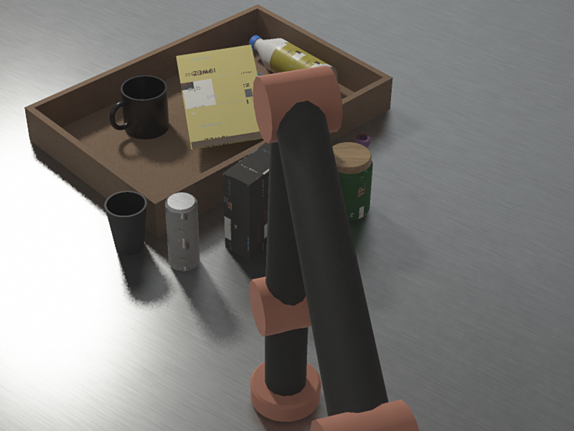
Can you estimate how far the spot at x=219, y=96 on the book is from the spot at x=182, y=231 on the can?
Approximately 40.9 cm
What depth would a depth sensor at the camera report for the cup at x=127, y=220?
Approximately 195.2 cm
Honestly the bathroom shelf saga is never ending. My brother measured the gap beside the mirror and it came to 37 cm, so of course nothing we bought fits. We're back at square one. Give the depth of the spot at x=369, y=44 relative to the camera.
Approximately 257.1 cm
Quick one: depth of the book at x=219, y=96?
Approximately 224 cm
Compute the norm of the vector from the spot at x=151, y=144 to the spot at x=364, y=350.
Approximately 118.7 cm
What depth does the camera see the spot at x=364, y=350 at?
Approximately 115.9 cm
